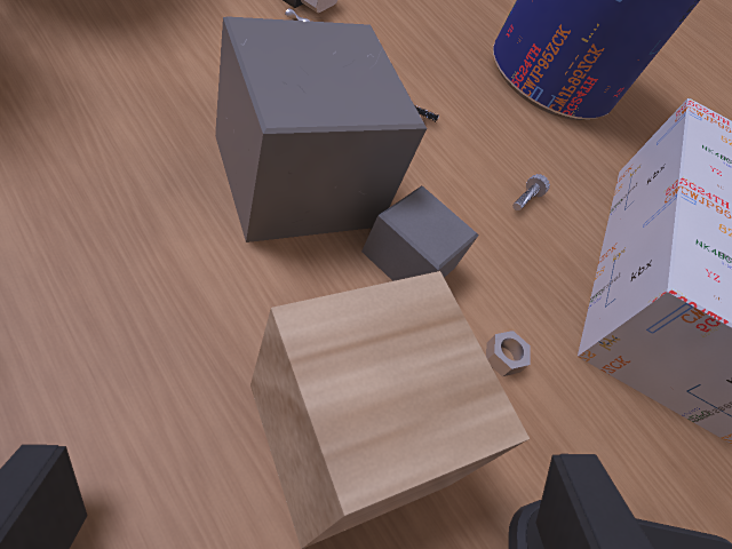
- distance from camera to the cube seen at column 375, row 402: 113 millimeters
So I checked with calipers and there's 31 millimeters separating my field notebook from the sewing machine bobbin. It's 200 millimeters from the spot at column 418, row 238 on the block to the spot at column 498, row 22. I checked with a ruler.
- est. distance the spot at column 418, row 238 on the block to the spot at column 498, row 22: 200 millimeters
